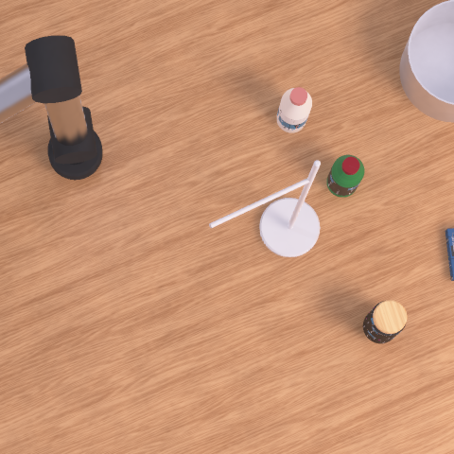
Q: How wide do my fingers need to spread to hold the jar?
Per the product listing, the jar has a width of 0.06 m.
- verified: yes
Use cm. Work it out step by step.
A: Real size ~ 6.0 cm (as stated)
No estimate is needed, so the answer is 6.0 cm.
